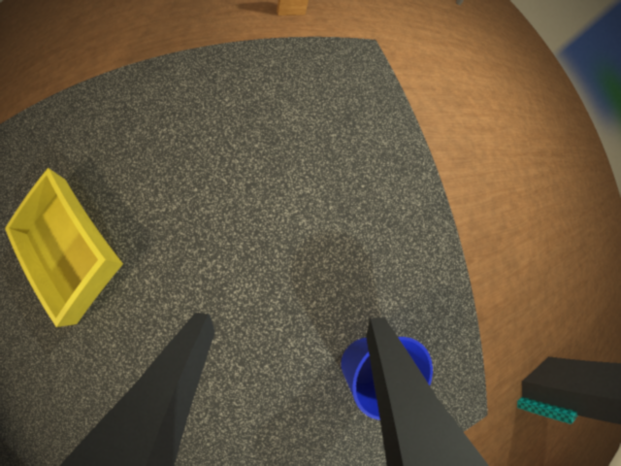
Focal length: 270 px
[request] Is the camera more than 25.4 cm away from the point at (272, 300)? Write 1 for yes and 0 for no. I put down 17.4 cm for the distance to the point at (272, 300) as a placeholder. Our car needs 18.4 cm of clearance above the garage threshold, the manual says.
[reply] 1
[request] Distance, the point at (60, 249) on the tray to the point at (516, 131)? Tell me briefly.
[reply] Estimated: 234.1 cm.
